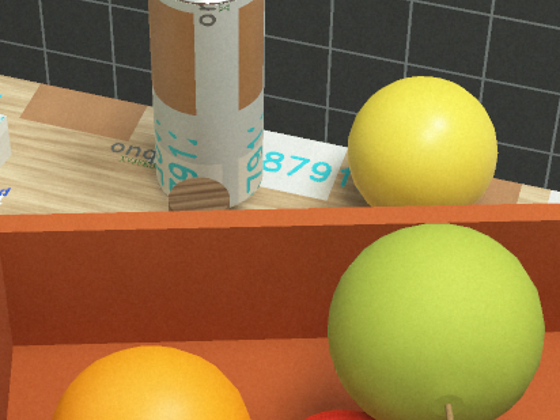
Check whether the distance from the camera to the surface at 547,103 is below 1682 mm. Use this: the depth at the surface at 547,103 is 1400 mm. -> Yes.
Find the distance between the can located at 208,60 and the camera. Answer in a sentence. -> The depth is 883 mm.
